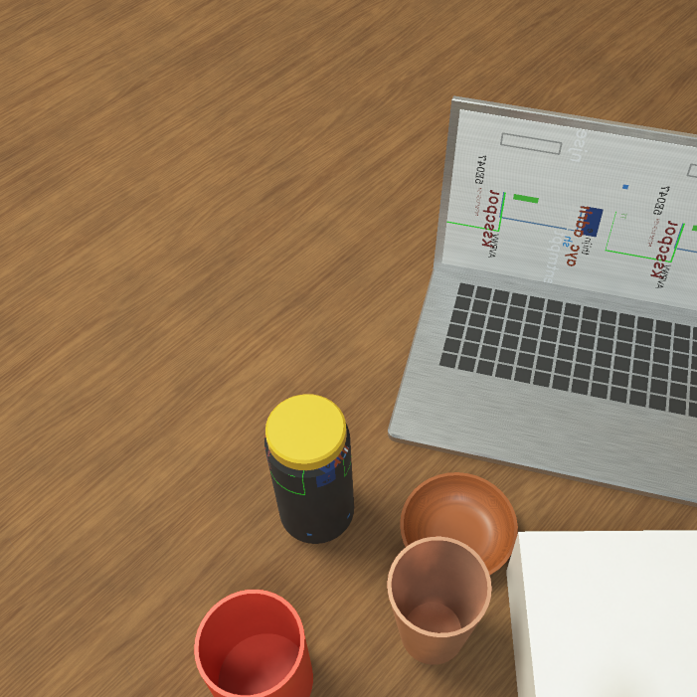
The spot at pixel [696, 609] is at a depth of 659 mm.
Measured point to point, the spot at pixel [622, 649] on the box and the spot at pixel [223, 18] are 1001 mm apart.
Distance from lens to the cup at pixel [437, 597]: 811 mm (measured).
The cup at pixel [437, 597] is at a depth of 811 mm.
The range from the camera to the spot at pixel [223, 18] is 1374 mm.
